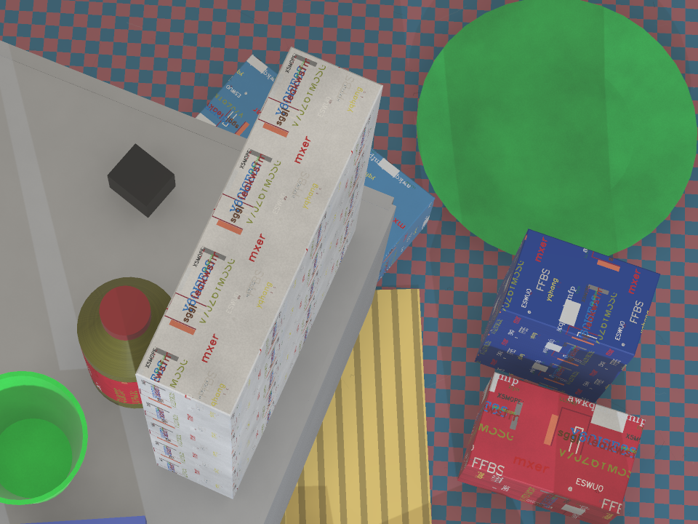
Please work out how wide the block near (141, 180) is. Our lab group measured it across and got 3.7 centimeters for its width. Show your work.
Real size = 3.7 cm, as given
Answer: 3.7 cm
